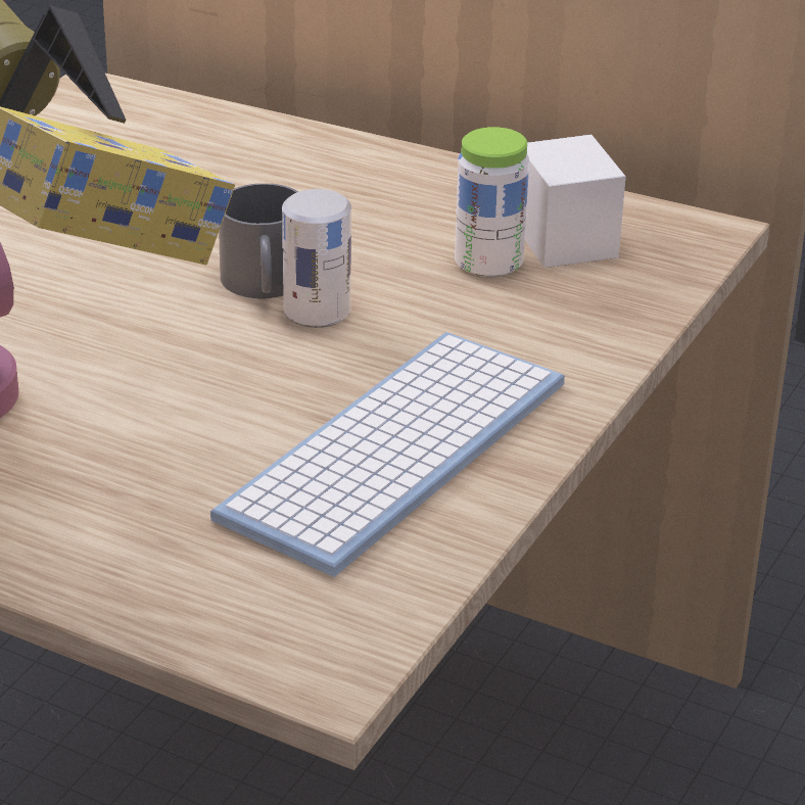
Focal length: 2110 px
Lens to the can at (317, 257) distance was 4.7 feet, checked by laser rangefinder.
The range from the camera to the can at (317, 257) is 4.7 feet.
